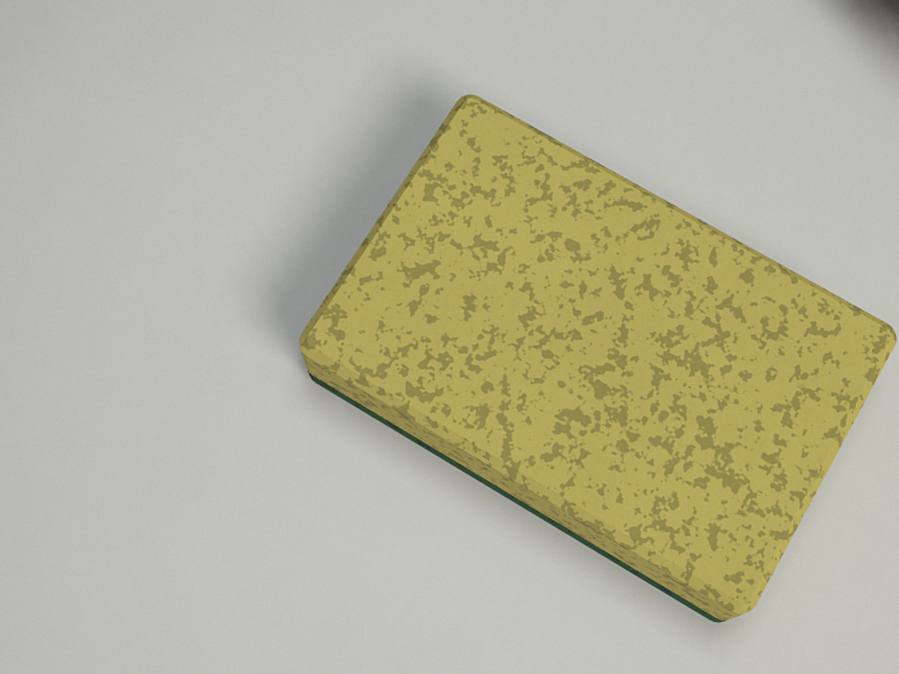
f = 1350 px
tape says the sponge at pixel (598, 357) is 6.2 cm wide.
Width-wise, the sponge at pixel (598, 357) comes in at 6.2 cm.
